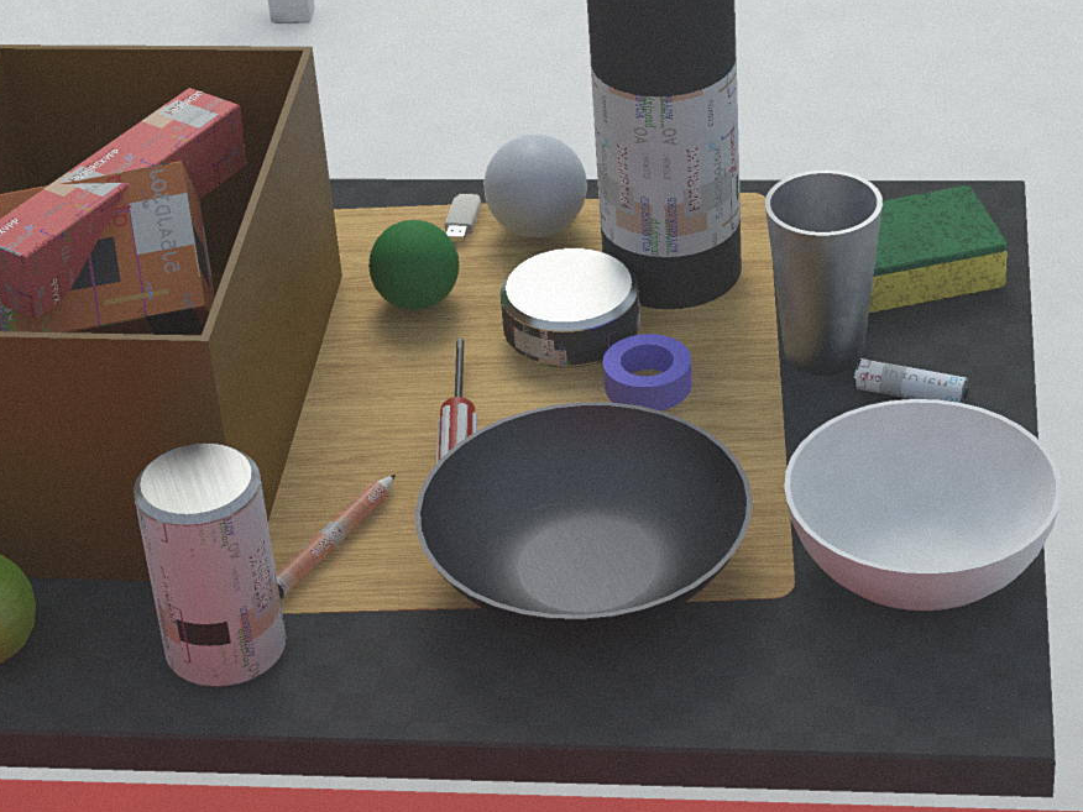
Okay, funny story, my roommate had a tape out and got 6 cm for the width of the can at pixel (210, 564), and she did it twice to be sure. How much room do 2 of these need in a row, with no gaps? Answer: 12 cm
